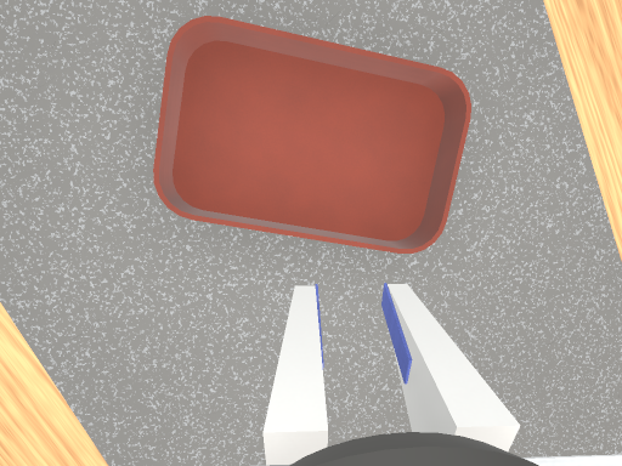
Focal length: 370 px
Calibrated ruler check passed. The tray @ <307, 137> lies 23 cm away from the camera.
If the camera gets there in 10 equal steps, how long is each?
2.3 cm
